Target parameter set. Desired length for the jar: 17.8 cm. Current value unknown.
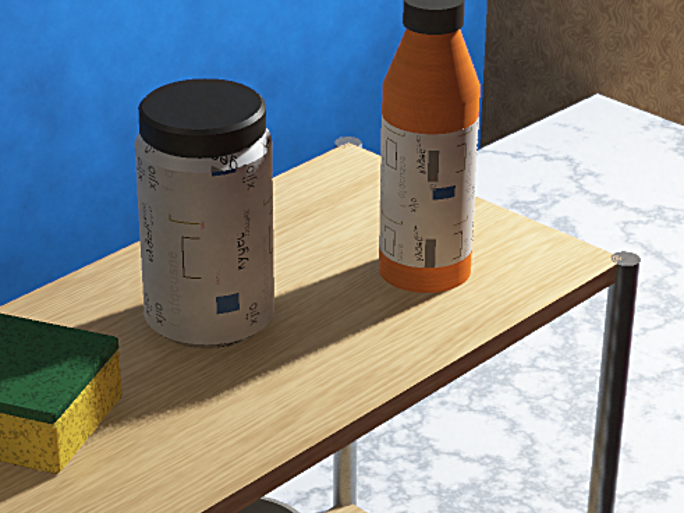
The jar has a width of 6.5 cm.
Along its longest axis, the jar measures 13.1 cm.
